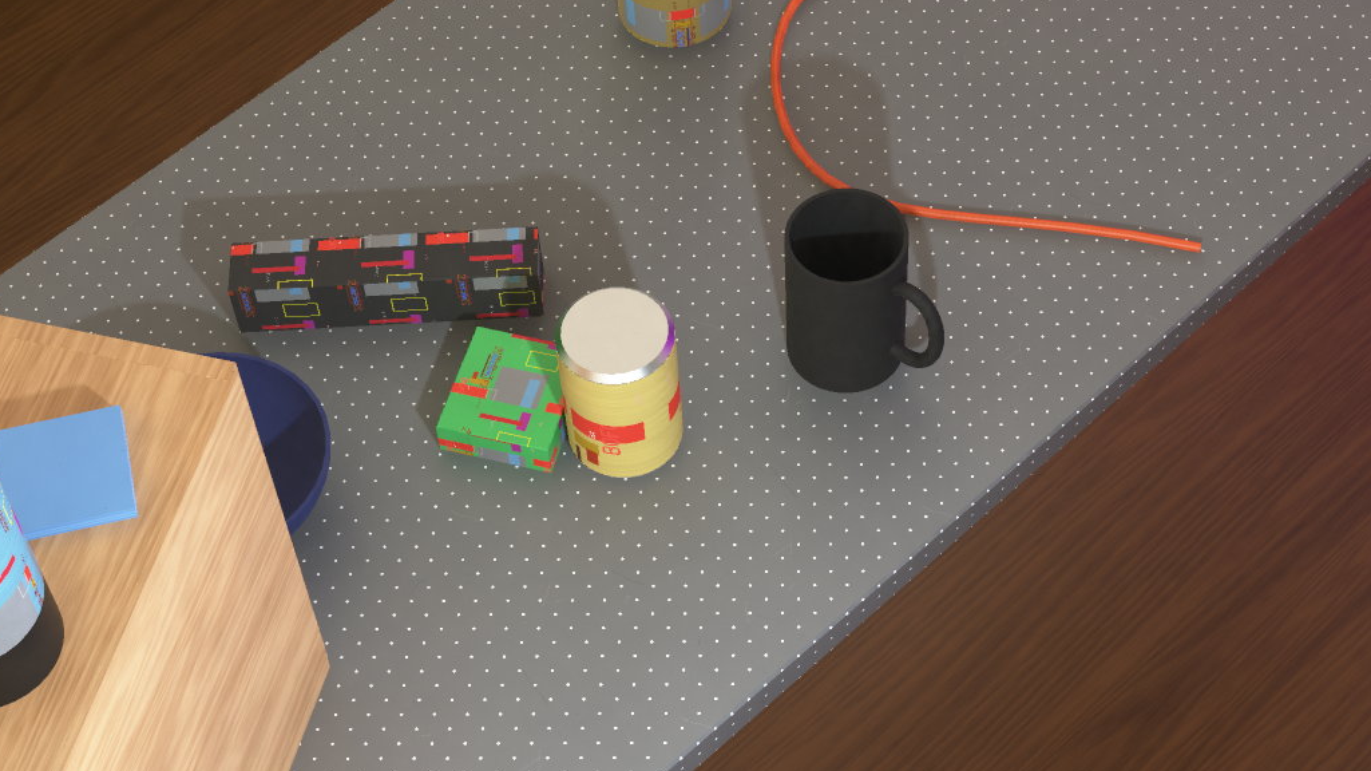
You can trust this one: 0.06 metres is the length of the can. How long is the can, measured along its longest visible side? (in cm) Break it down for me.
Physical size ≈ 6.0 cm, as given
So the length is 6.0 cm.
